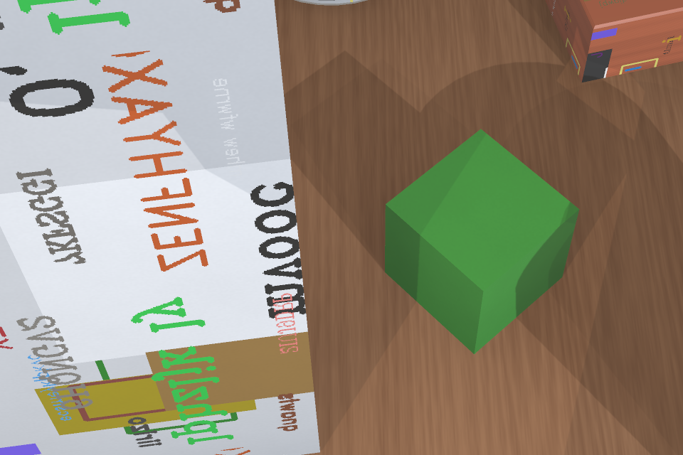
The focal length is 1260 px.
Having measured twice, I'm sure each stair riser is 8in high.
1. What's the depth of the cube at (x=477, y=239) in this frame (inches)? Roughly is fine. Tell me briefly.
Close to 14in.
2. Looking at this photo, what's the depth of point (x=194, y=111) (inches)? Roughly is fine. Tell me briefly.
Somewhere near 9in.
